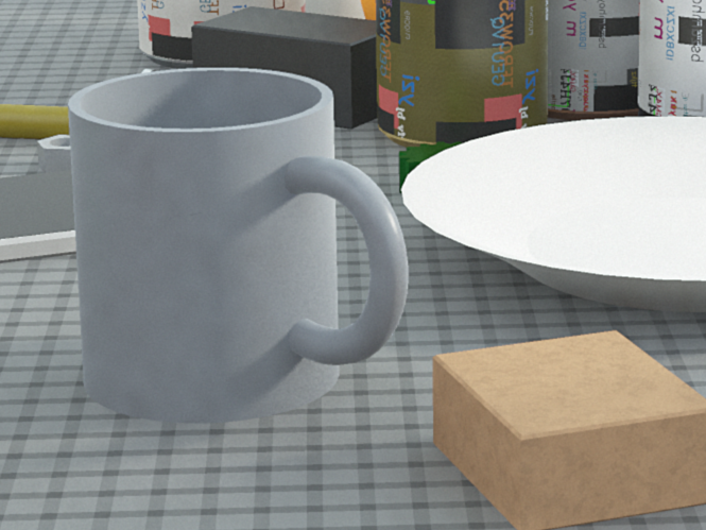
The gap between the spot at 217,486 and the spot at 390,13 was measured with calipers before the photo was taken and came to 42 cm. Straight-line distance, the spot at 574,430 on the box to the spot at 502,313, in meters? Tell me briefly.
Straight line: 0.202 meters.
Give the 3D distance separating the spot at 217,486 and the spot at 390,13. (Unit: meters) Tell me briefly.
From what you told me, 0.42 meters.
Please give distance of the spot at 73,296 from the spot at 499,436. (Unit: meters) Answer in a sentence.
It comes to 0.27 meters.
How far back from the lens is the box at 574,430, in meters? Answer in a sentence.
That's 0.71 meters.
